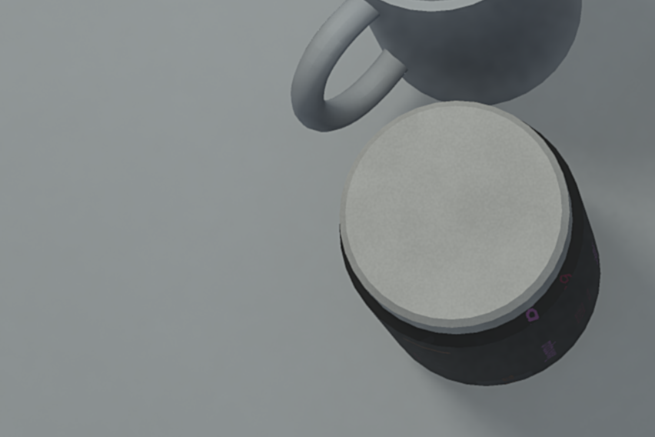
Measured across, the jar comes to 0.07 meters.
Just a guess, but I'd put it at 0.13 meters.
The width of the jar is 0.07 meters.
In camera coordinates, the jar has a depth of 0.783 meters.
